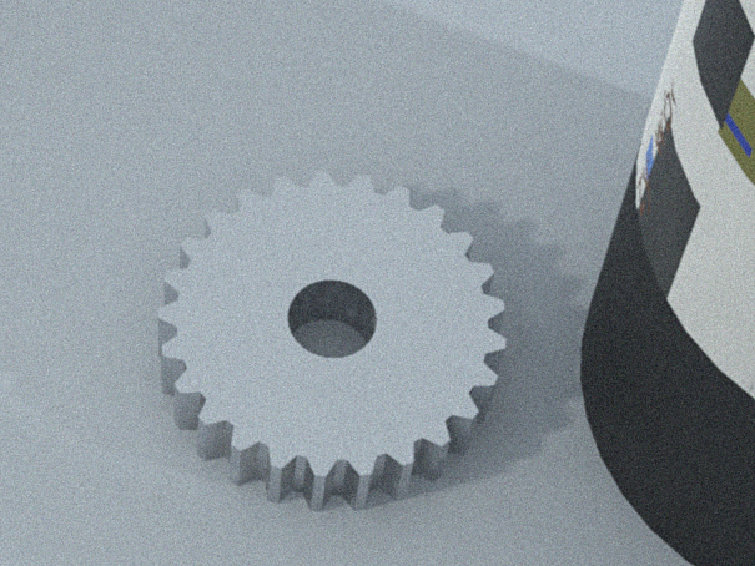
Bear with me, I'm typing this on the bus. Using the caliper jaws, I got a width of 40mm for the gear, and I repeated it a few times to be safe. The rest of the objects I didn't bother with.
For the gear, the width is 40mm.
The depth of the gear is 279mm.
